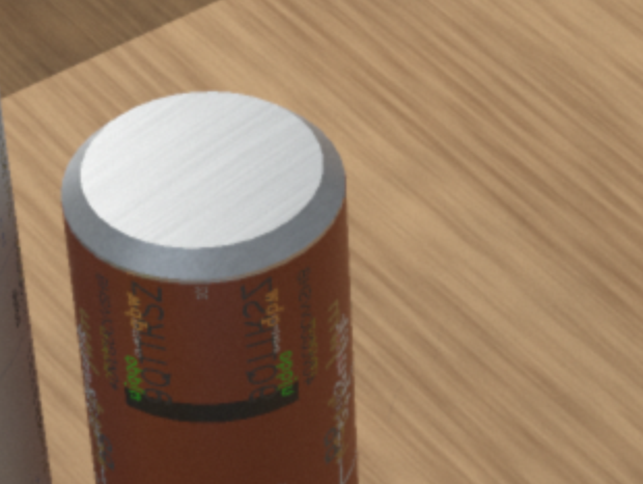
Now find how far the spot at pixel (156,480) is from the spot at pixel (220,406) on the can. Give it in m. 0.026 meters.
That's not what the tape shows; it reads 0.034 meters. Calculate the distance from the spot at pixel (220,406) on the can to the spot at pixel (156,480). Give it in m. 0.034 meters.
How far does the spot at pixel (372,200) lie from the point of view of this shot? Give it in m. 1.023 meters.
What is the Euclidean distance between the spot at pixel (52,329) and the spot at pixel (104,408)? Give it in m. 0.196 meters.
